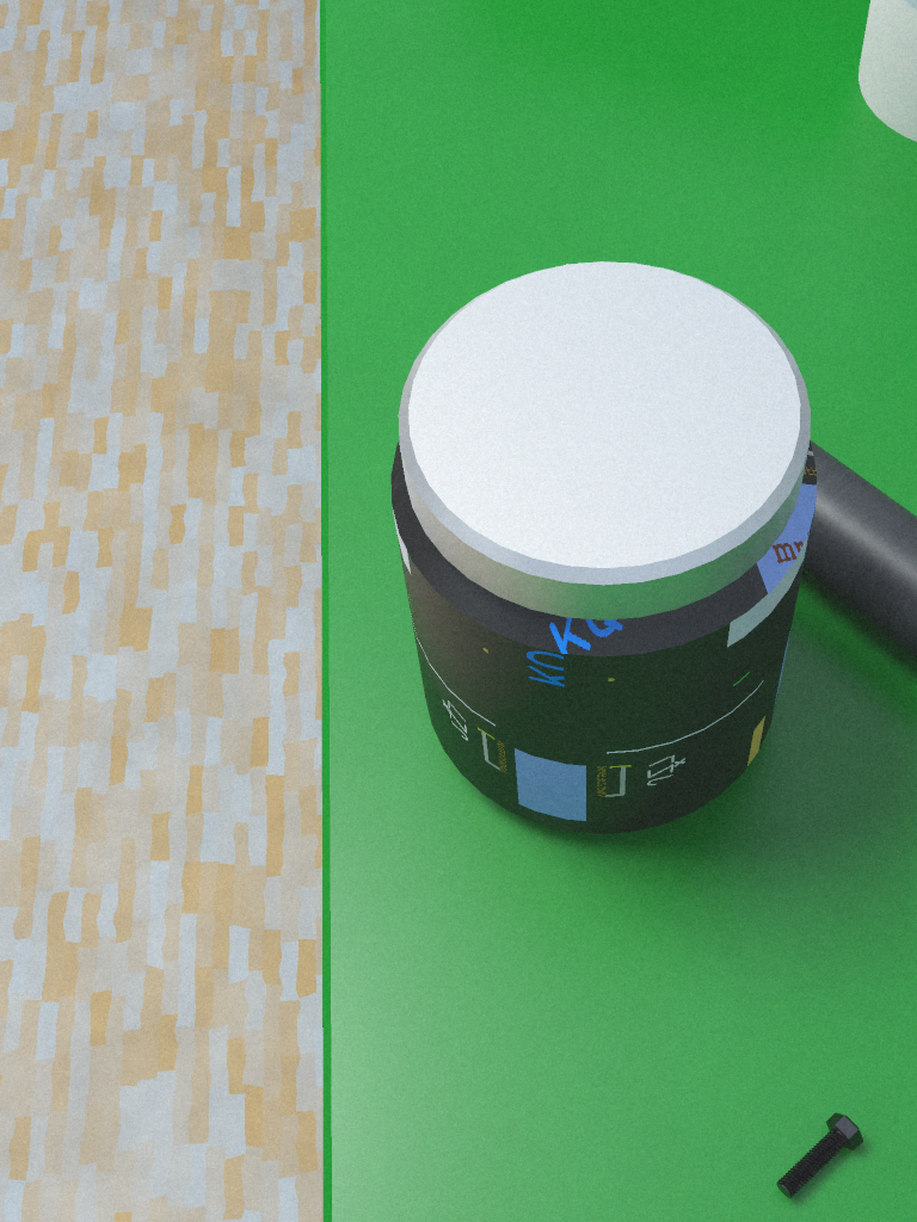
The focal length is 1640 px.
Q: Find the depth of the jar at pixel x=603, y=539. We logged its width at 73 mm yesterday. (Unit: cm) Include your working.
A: Real size = 7.3 cm (from the question)
Opposite edges: (399, 547), (806, 547)
Size in pixels = 806 - 399 = 407 px
Depth = focal length * real size / size in pixels = 1640 * 7.3 / 407 = 29.4 cm
